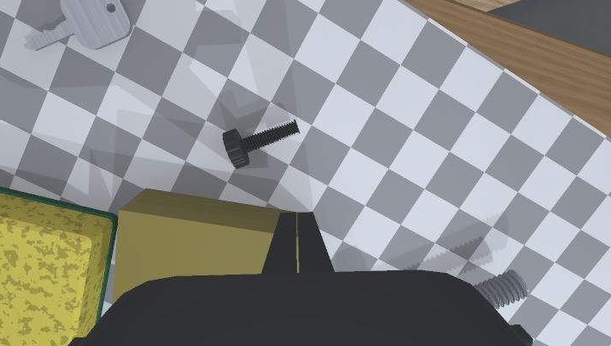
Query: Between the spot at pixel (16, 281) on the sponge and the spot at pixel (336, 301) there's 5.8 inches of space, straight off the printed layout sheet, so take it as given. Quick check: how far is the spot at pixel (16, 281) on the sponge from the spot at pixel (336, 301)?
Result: 5.8 inches
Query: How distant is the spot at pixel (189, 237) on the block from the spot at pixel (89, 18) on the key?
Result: 3.7 inches
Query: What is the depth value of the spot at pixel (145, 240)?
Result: 5.3 inches
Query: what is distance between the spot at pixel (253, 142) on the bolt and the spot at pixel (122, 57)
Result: 2.5 inches
